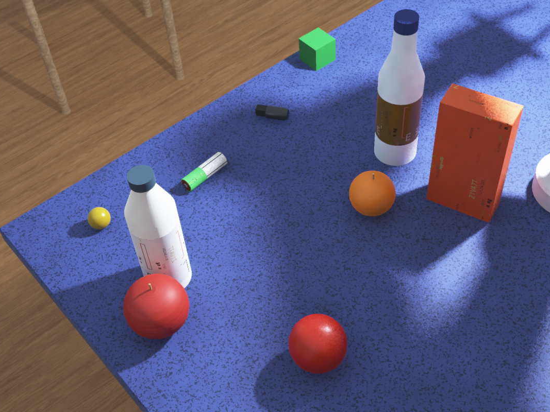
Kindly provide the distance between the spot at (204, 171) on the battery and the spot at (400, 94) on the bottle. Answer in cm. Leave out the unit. 29
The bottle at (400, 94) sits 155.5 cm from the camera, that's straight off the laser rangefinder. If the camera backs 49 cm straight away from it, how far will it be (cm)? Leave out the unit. 204.5
